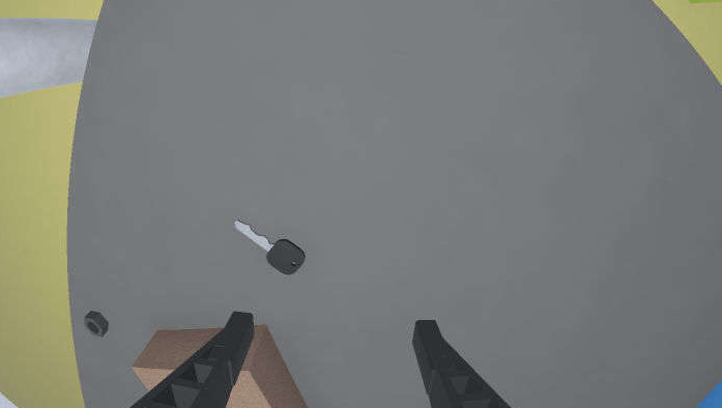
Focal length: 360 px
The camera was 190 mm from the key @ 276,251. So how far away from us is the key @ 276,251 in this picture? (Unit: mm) 190
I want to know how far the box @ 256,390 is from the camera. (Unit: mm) 182
